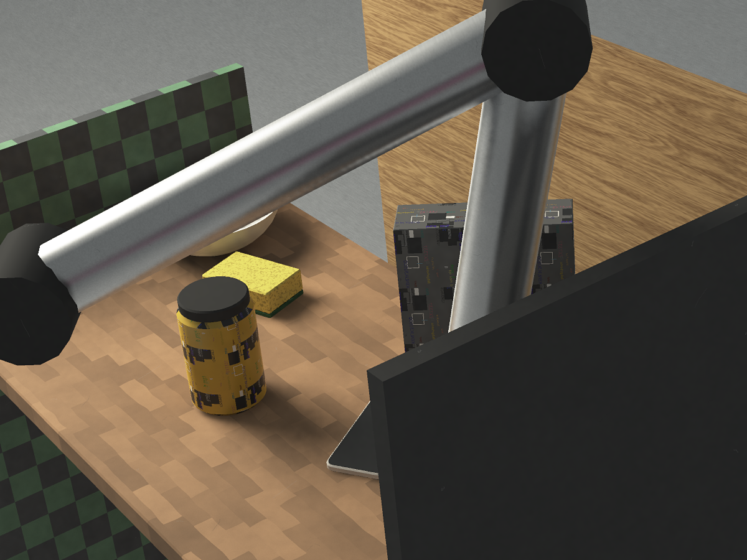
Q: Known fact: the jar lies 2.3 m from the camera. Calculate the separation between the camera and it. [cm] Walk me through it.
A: Distance ≈ 230.0 cm (as stated)
There's nothing to calculate: the depth is 230.0 cm.
